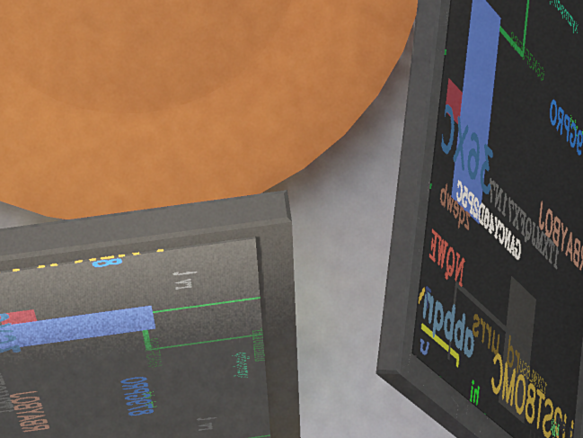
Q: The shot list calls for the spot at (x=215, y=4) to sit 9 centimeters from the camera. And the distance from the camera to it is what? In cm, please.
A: 127.2
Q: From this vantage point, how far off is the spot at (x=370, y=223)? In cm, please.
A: 125.1
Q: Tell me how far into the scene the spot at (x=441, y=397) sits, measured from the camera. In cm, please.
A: 107.9
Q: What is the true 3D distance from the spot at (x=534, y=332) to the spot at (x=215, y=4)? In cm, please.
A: 19.7
